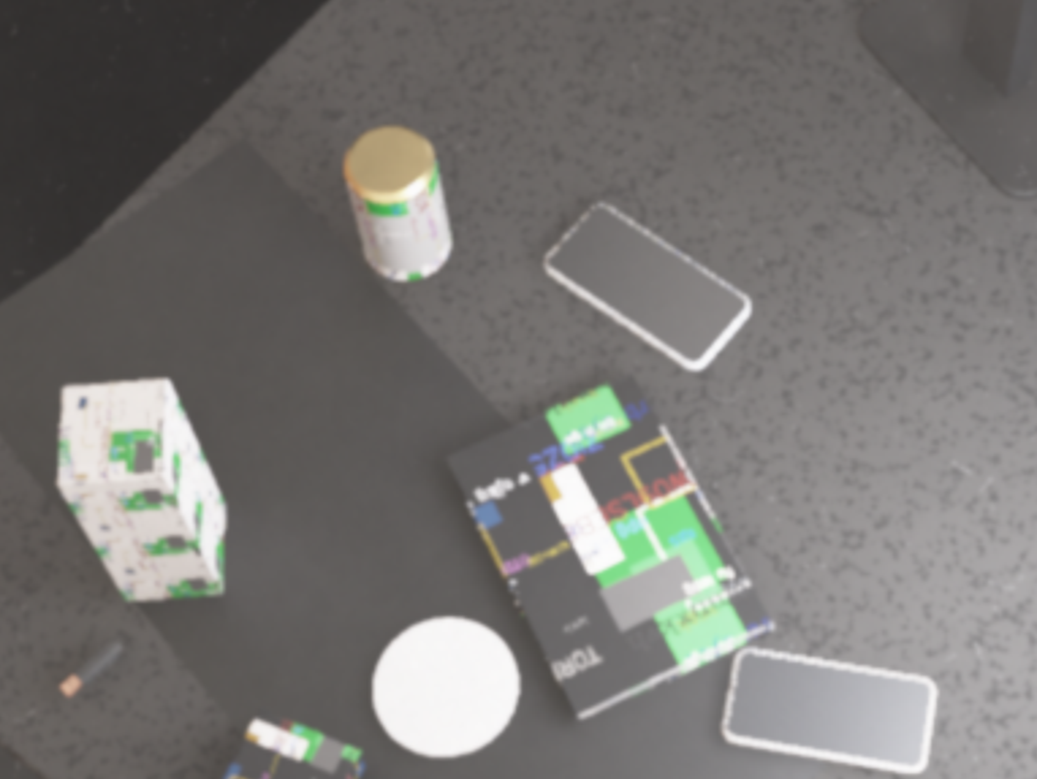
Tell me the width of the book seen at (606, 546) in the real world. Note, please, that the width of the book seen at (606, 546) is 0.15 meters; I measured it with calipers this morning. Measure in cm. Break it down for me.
Actual span ≈ 15.0 cm (from the question)
There's nothing to calculate: the width is 15.0 cm.
